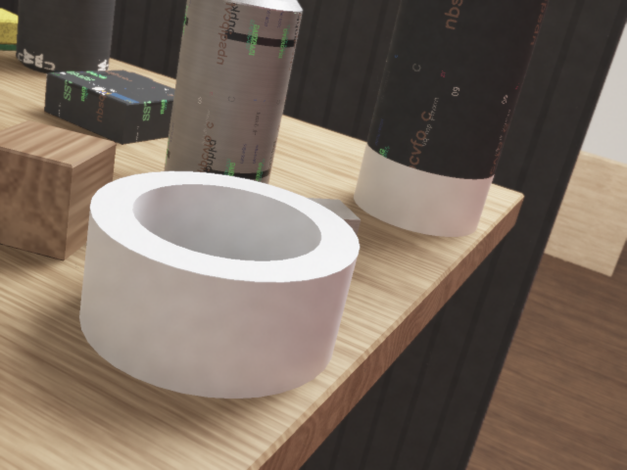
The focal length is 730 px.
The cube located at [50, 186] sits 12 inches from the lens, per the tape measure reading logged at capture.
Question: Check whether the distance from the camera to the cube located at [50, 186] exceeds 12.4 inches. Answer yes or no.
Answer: no

